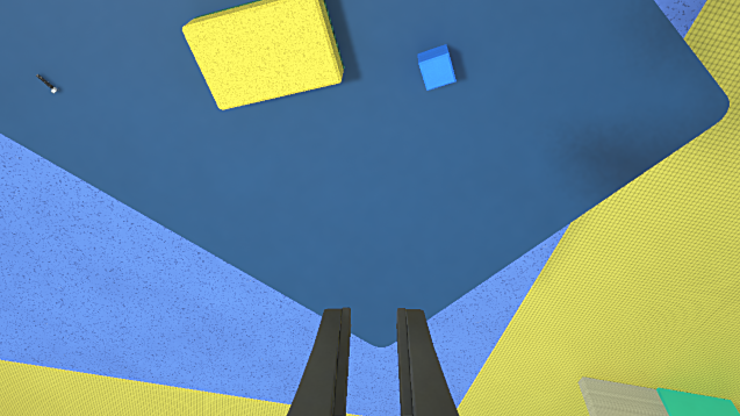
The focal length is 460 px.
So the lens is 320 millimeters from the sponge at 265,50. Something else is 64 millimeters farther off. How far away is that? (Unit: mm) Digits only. 384
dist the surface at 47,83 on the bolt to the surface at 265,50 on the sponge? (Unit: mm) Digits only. 188
